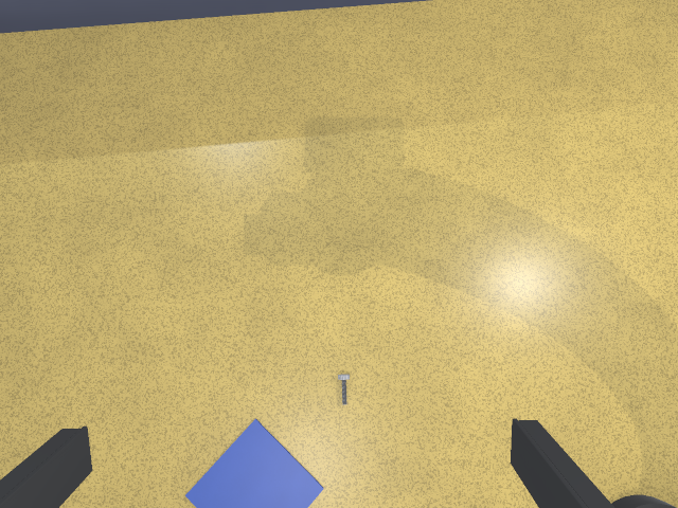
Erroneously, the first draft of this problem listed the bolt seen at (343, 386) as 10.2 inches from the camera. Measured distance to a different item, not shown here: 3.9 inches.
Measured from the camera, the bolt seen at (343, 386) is 12.8 inches away.
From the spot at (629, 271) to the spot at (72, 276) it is 19.4 inches.
